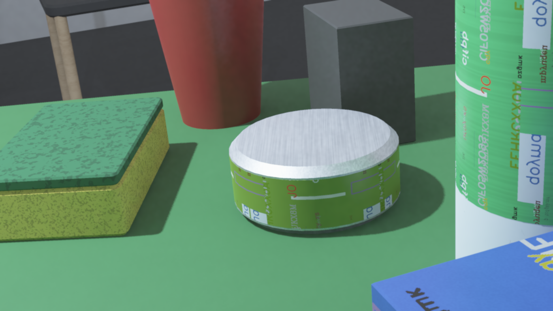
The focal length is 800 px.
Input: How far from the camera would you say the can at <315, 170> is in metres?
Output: 0.361
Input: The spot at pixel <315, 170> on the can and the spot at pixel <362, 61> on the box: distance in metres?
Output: 0.104
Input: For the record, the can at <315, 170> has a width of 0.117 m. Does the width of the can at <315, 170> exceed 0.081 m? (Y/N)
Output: Y
